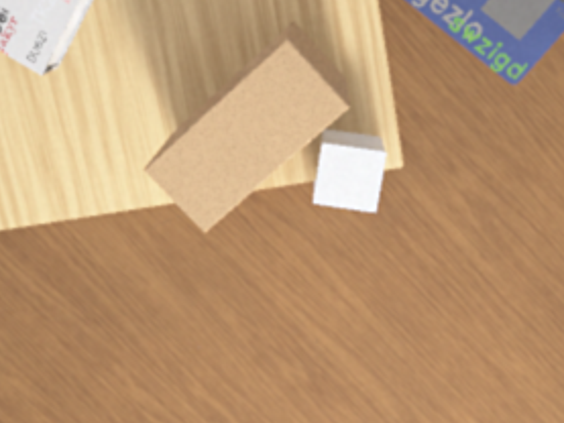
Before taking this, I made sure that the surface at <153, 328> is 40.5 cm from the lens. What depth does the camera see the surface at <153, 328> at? 40.5 cm.
